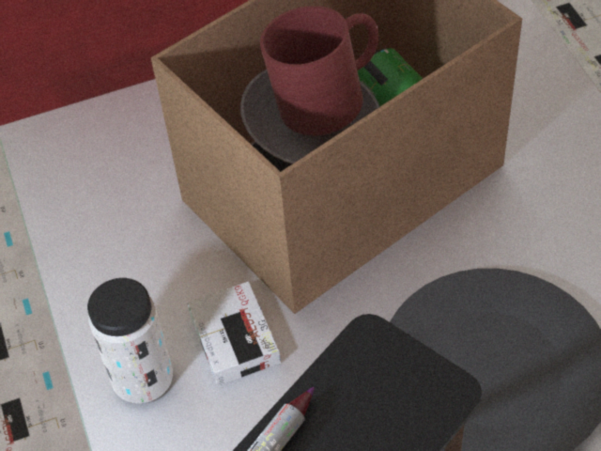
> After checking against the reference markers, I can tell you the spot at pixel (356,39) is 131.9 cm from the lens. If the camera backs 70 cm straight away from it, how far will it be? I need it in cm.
201.9 cm
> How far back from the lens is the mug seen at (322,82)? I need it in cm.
approx. 110.6 cm
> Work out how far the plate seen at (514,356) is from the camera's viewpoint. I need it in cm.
approx. 115.1 cm
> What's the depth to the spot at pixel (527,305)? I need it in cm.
approx. 117.9 cm
